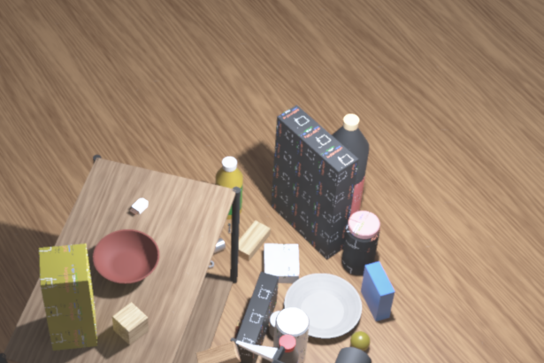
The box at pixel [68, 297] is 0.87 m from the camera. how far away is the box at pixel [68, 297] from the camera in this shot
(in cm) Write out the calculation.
Depth = 87.0 cm, as given
There's nothing to calculate: the depth is 87.0 cm.
